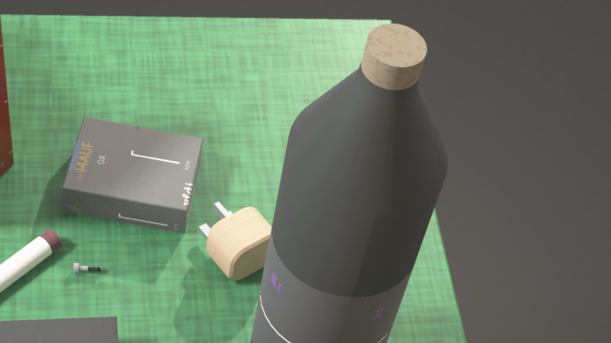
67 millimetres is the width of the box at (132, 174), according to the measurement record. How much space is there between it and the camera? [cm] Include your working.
Real size = 6.7 cm, as given
Opposite edges: (69, 163), (195, 186)
Apparent size = √((195 − 69)² + (186 − 163)²) = 128 px
Focal length ≈ 1220 px
Distance from the camera = focal length × real size ÷ apparent size = 1220 × 6.7 ÷ 128 = 63.9 cm
